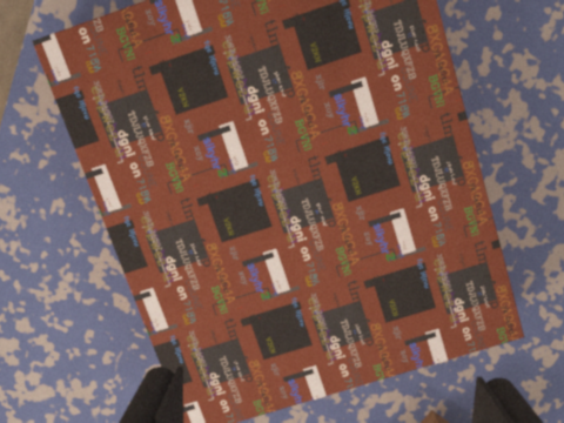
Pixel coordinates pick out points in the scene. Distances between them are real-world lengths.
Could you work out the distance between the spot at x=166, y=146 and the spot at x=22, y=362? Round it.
17 cm

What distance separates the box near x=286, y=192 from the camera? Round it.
26 cm

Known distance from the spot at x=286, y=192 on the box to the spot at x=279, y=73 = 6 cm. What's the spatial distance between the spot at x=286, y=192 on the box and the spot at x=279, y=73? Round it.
6 cm

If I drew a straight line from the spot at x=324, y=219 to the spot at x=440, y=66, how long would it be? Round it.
10 cm

